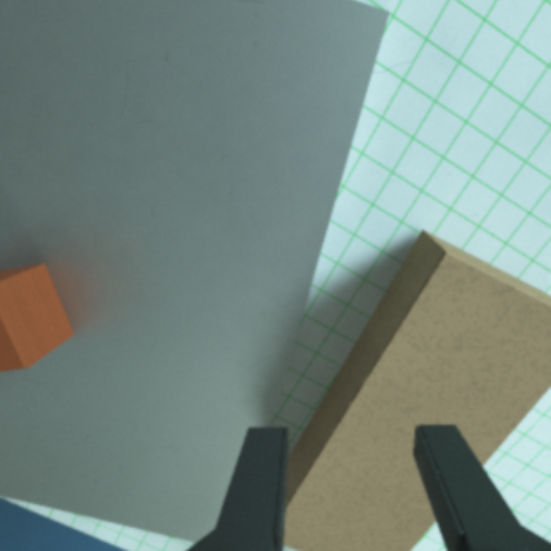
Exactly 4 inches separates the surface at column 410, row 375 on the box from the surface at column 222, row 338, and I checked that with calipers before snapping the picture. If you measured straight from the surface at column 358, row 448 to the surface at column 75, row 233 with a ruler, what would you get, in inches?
roughly 6.8 inches
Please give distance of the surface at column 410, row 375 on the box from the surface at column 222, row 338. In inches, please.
4 inches
